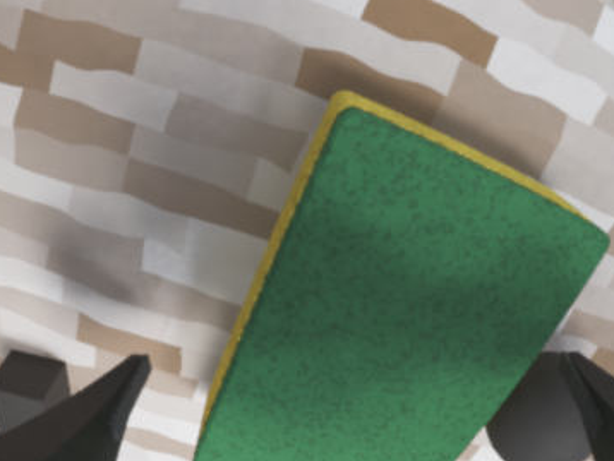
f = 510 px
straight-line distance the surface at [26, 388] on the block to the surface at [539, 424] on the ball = 15.3 centimeters
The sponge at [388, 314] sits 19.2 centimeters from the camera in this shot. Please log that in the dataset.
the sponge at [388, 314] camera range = 19.2 centimeters
